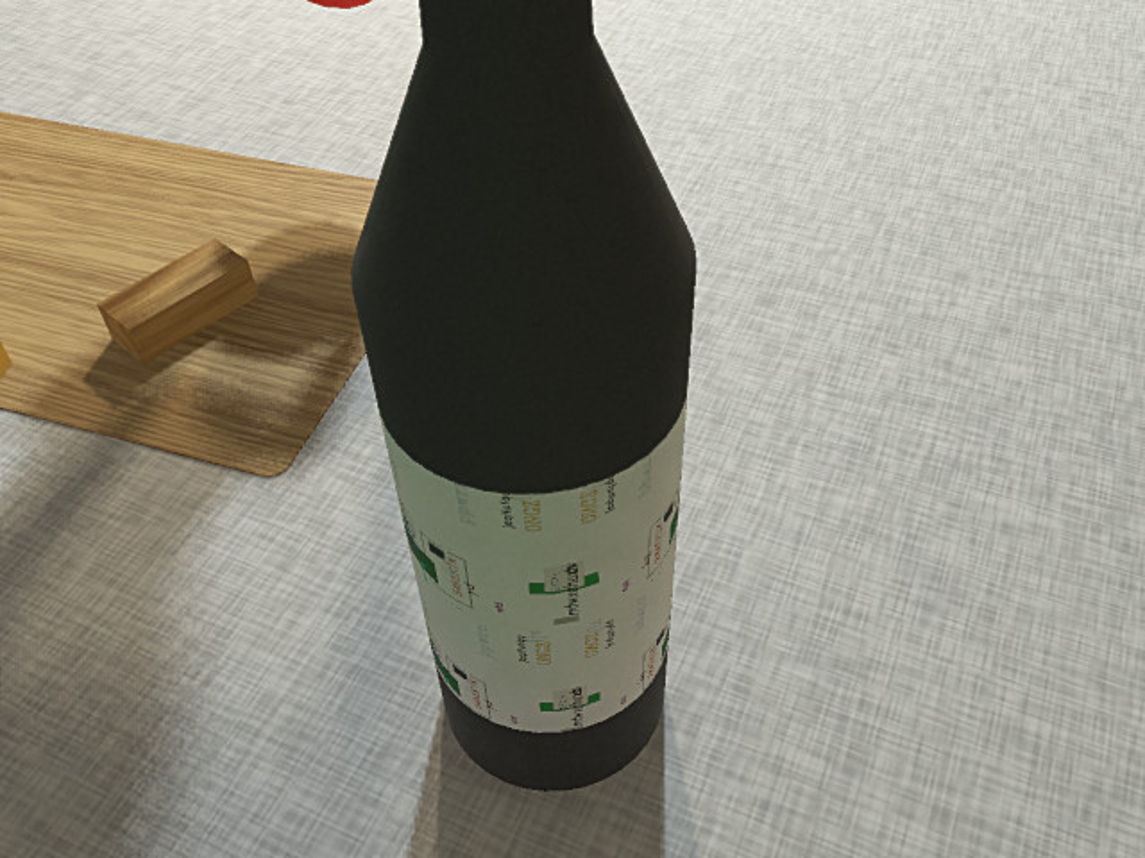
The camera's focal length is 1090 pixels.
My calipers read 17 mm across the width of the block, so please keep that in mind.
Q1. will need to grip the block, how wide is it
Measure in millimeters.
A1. 17 mm

